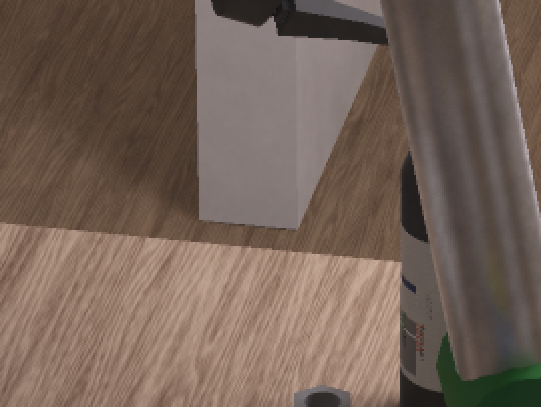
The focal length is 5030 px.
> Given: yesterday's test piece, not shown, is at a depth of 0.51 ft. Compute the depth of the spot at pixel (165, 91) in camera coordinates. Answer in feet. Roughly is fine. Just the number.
17
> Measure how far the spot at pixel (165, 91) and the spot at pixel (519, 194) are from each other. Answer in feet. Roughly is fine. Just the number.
7
